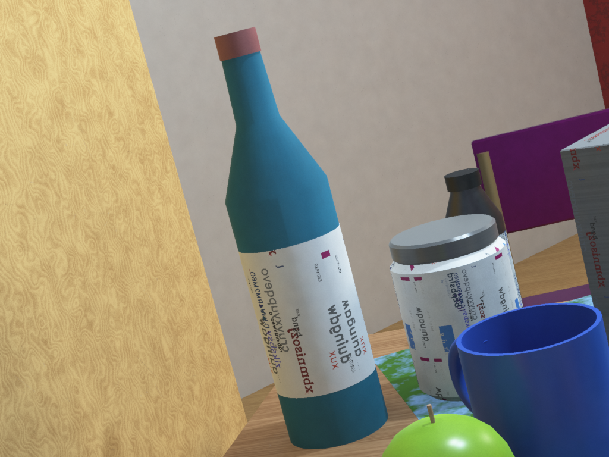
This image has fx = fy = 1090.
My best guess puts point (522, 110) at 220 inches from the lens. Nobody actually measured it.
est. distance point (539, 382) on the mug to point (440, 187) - 151.5 inches.
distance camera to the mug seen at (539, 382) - 24.4 inches.
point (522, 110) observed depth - 186.2 inches.
